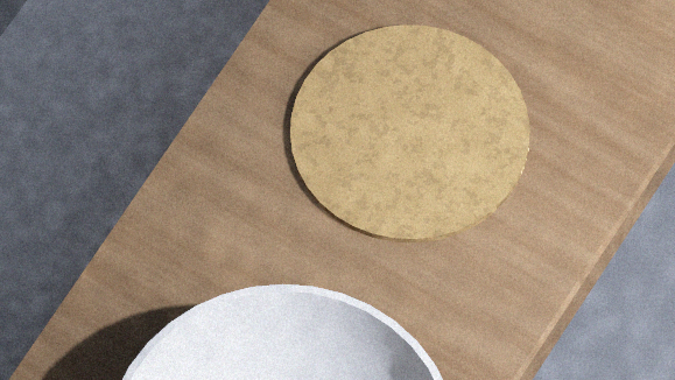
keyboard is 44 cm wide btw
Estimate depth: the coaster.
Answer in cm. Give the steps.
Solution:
Real span ≈ 9.8 cm
Edges: (290, 134), (528, 134)
Apparent span = 528 - 290 = 238 px
Focal length ≈ 2910 px
Distance = focal length × real span / apparent span = 2910 × 9.8 / 238 = 119.8 cm
